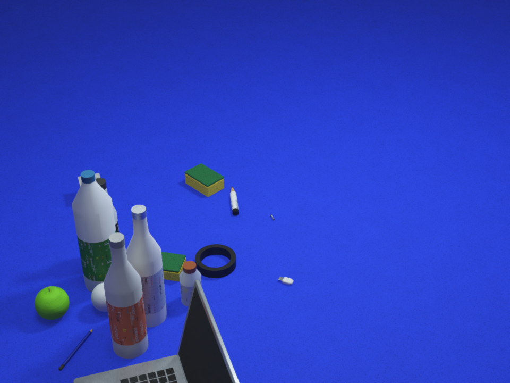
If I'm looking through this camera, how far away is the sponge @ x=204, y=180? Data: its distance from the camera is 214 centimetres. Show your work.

Distance = 214.0 cm (given)
There's nothing to calculate: the depth is 214.0 cm.
